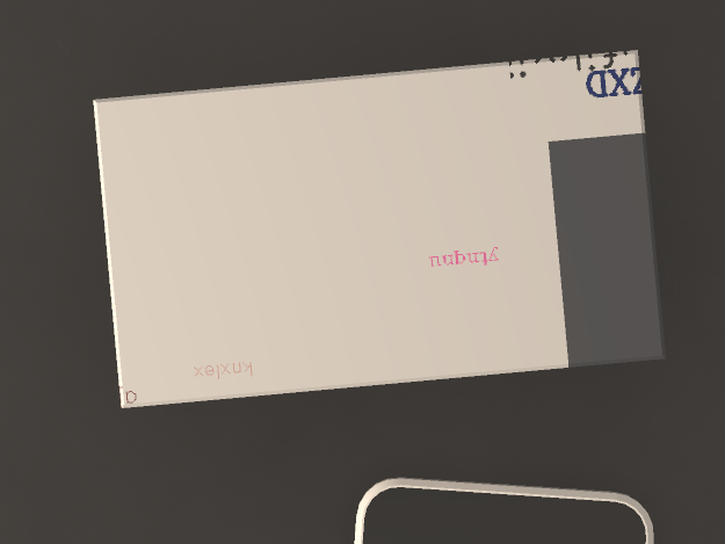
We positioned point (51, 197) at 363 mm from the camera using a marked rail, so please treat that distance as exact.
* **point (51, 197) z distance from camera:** 363 mm
